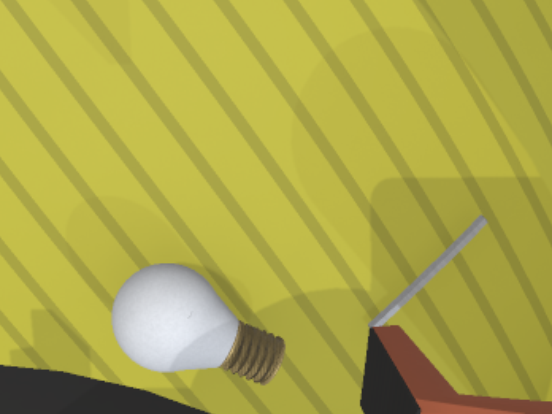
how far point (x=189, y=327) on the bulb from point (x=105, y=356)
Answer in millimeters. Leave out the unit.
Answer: 42
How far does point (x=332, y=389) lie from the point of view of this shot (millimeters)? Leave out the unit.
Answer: 191
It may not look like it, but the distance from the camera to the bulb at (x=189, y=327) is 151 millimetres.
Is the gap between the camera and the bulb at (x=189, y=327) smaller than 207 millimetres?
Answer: yes
